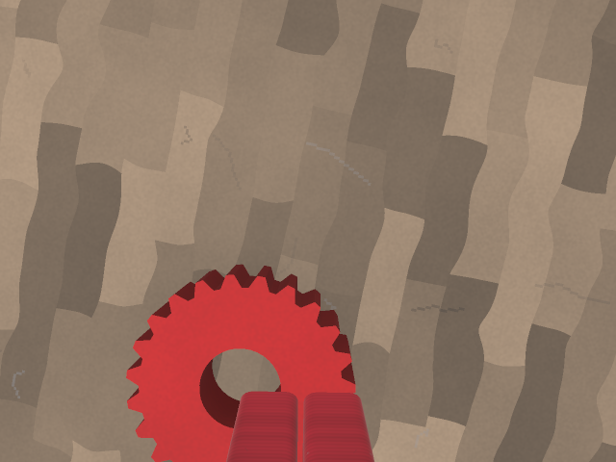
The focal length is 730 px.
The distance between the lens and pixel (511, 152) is 151mm.
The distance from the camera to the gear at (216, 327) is 137mm.
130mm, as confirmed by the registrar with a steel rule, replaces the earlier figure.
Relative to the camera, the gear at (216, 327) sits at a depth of 130mm.
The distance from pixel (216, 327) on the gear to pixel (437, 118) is 59mm.
